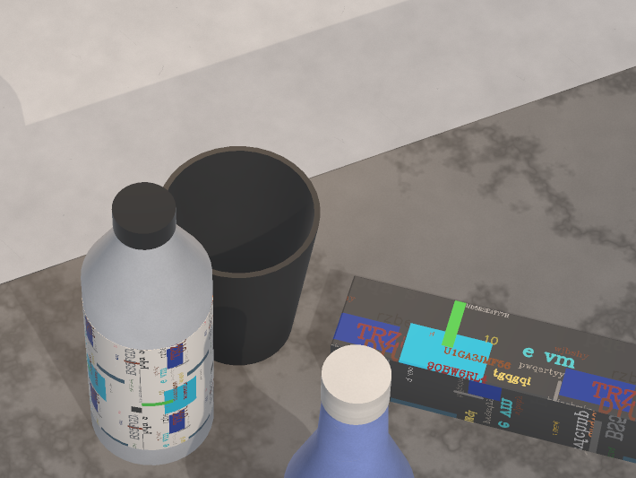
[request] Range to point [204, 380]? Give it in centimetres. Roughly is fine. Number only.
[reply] 141
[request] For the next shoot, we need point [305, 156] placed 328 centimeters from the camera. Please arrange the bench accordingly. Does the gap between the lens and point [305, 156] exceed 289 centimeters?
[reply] No.
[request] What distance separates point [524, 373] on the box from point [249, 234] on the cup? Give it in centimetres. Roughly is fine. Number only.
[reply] 17
